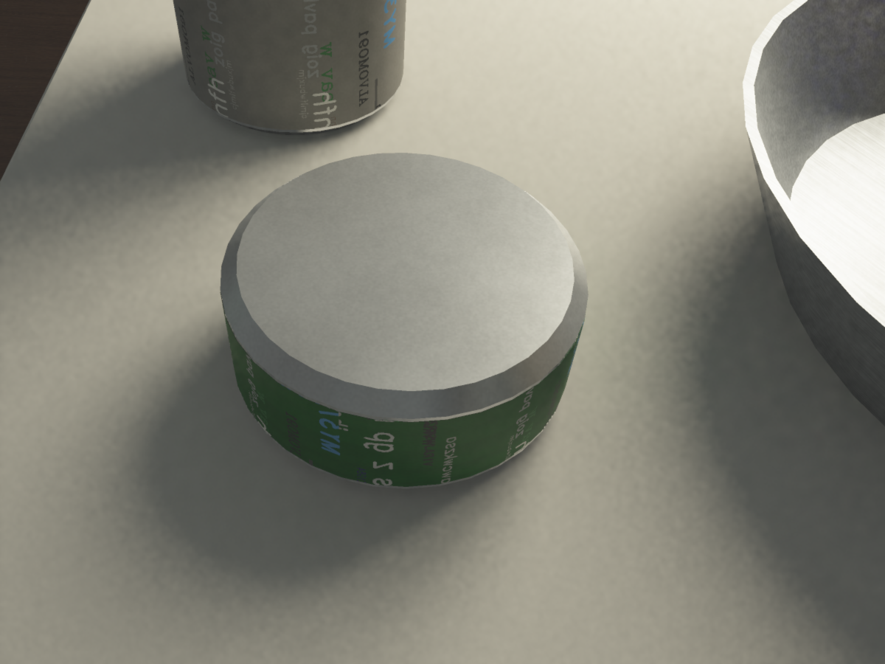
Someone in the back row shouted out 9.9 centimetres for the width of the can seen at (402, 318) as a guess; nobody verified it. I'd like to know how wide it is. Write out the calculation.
Distance ≈ 19.2 cm
Edge pixels: (228, 334), (586, 305)
Span in pixels = √((586 - 228)² + (334 - 305)²) = 359 px
Focal length ≈ 870 px
True span = distance × span in pixels / focal length = 19.2 × 359 / 870 = 7.9 cm
